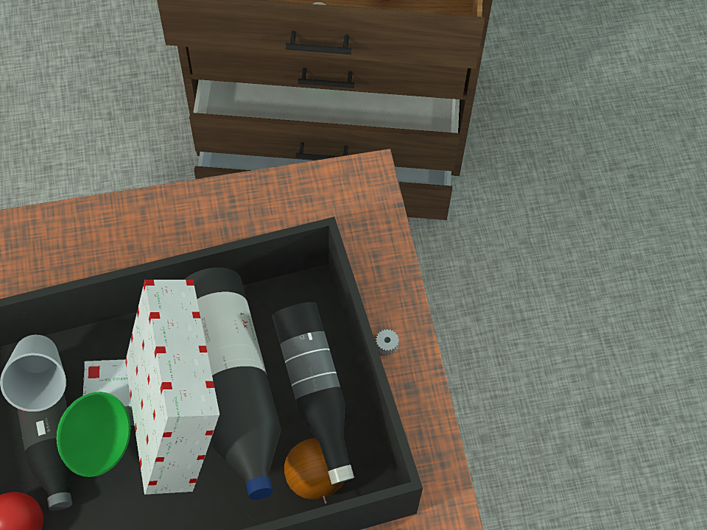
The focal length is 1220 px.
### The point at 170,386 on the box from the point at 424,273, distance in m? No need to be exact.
1.2m.

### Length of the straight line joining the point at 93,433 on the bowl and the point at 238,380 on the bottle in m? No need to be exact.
0.2m.

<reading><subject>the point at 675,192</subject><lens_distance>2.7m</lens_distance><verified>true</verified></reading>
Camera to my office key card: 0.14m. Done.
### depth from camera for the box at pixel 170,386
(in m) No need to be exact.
1.4m.

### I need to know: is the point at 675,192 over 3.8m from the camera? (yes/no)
No.

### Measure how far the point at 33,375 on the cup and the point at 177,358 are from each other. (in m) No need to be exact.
0.3m.

